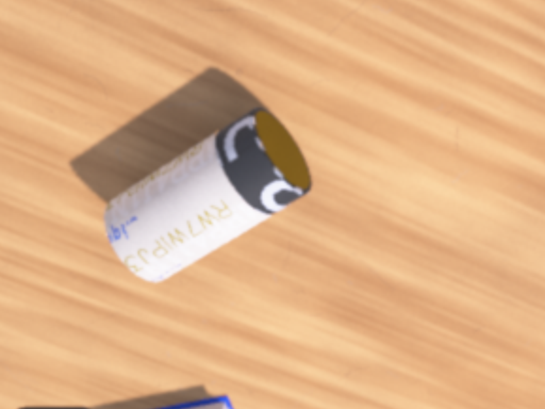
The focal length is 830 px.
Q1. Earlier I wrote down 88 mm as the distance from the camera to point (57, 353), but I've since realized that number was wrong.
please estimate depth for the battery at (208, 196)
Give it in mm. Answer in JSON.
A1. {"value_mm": 212}

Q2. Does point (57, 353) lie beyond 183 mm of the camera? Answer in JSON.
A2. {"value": true}

